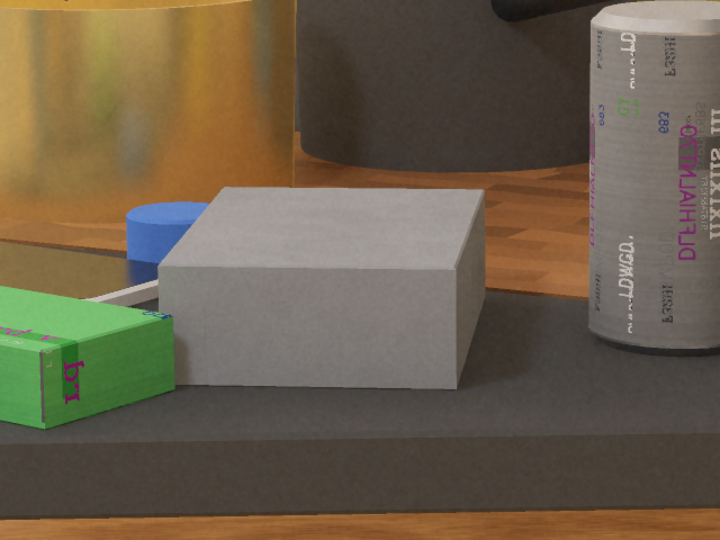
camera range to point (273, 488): 99 centimeters
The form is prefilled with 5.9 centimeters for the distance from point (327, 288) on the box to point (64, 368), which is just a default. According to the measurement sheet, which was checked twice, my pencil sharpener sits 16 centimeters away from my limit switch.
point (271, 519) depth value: 208.9 centimeters
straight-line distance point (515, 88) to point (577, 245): 18.5 centimeters
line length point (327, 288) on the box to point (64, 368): 9.9 centimeters
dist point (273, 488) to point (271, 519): 110.4 centimeters
